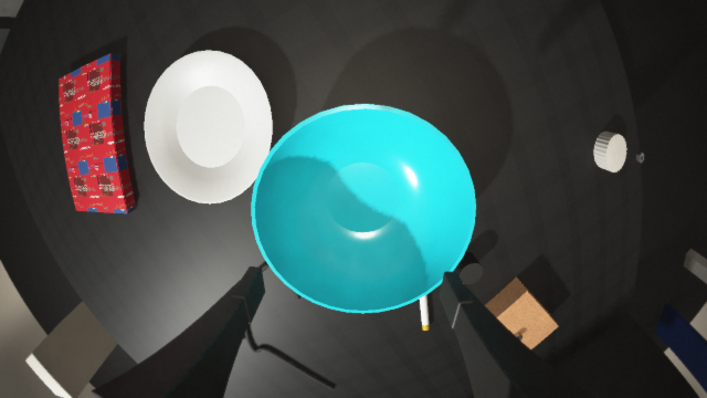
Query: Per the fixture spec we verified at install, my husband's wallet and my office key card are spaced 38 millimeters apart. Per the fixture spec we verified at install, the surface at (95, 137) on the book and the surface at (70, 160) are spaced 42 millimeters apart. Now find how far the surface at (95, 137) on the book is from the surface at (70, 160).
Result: 42 millimeters
